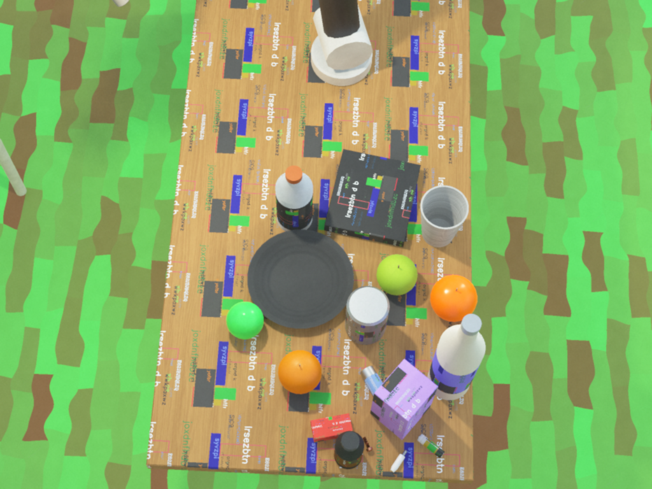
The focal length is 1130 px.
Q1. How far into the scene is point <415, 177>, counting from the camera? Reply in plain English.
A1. Roughly 7 ft from the viewpoint.

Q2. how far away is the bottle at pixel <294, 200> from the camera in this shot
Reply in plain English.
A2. I'd estimate 6.5 ft.

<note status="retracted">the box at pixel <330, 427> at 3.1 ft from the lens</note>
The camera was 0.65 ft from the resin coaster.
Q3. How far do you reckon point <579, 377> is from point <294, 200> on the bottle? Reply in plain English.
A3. Somewhere around 3.7 ft.

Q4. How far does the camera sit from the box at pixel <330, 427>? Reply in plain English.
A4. About 6.4 ft from the camera.

